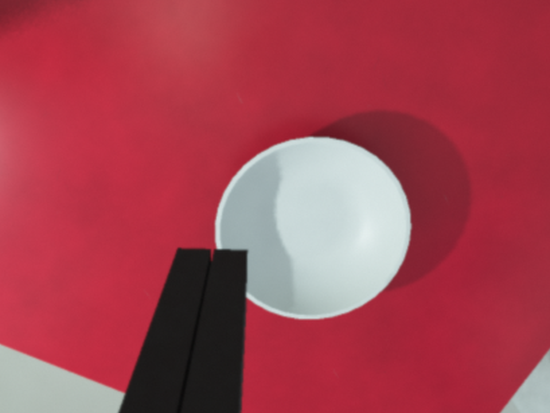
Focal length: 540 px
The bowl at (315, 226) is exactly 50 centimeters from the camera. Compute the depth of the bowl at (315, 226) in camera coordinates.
50 centimeters
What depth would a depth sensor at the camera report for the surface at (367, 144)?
48.2 centimeters
